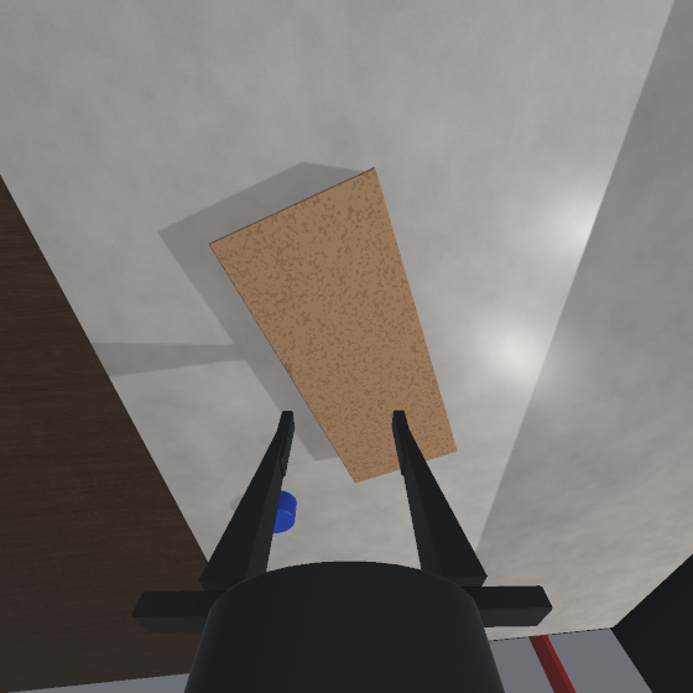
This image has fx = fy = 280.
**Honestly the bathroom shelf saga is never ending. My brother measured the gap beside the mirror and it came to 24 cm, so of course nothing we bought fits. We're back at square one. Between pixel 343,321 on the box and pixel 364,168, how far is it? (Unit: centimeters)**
9.8cm

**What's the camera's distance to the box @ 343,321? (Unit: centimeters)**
18.9cm

